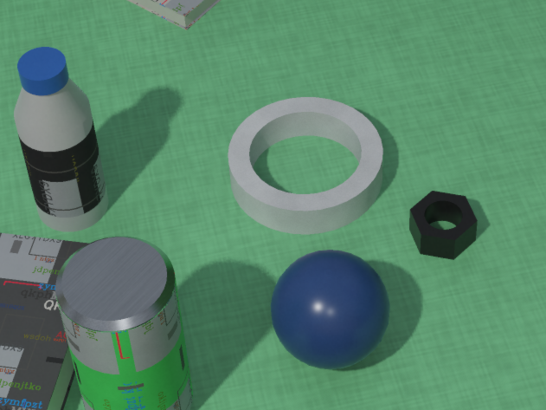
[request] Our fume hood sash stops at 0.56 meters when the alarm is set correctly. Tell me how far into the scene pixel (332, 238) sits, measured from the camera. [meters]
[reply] Around 0.977 meters.
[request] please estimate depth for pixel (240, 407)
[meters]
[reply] Around 0.894 meters.
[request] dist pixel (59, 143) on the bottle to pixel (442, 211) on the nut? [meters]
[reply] Around 0.255 meters.
